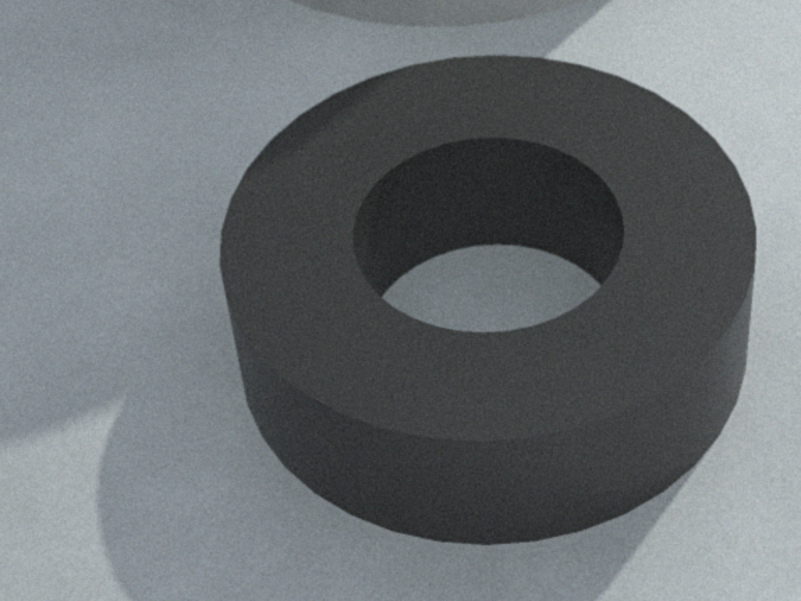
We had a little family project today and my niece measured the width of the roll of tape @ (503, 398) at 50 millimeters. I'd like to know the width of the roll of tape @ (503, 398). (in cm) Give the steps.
Real span ≈ 5.0 cm, as given
No estimate is needed, so the answer is 5.0 cm.
